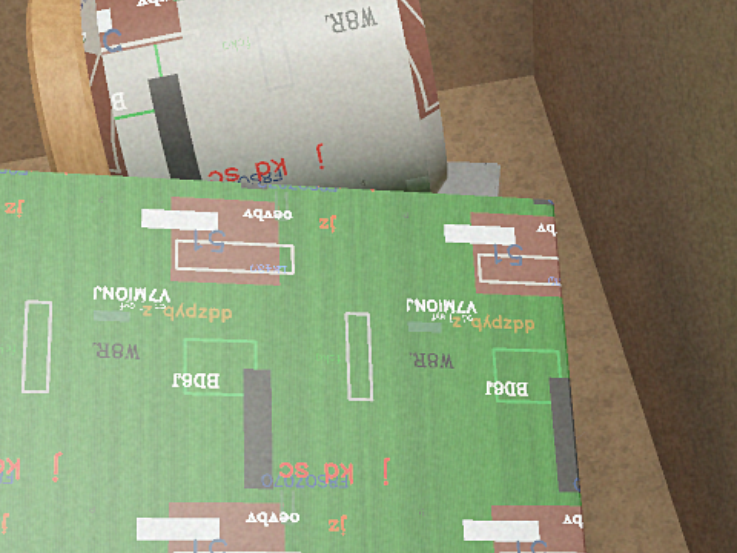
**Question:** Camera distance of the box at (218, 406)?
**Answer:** 15 inches

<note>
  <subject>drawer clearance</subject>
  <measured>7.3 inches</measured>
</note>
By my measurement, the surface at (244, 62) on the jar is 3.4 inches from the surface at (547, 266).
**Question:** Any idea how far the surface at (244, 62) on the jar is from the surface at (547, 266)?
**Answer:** 3.4 inches

